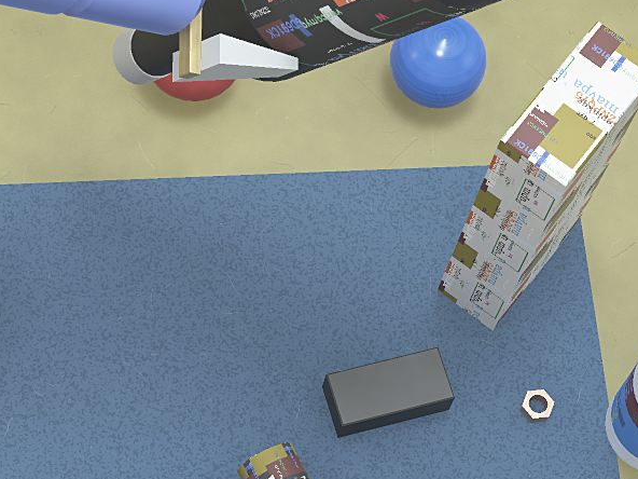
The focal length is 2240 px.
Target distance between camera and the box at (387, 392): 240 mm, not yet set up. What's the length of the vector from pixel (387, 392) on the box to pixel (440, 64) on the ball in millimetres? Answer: Approx. 193 mm
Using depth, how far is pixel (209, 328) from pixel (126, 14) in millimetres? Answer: Approx. 321 mm
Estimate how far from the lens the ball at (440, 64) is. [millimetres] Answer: Approx. 1278 mm
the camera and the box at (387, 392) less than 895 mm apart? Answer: No
